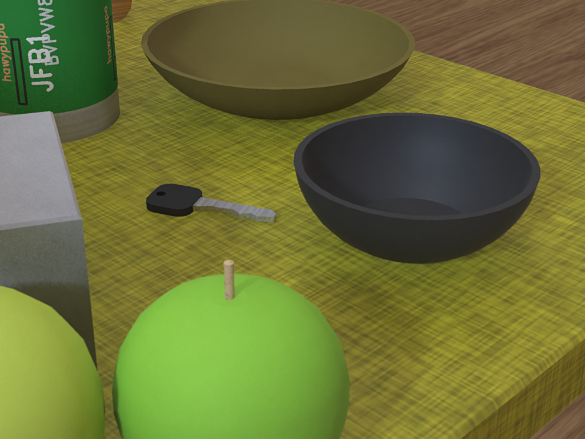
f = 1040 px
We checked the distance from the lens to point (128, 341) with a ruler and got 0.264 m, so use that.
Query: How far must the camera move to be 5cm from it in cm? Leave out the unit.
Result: 21.4
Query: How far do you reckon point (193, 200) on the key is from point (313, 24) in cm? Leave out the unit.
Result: 18.4
